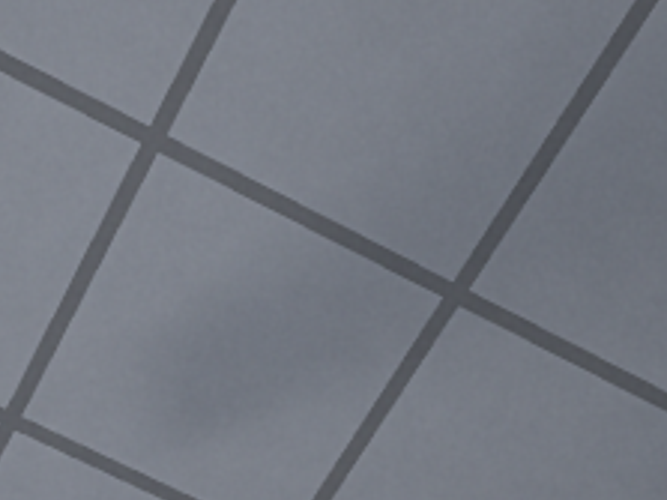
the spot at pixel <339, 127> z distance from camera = 12.8 cm
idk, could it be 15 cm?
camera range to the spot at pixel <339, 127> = 12.8 cm
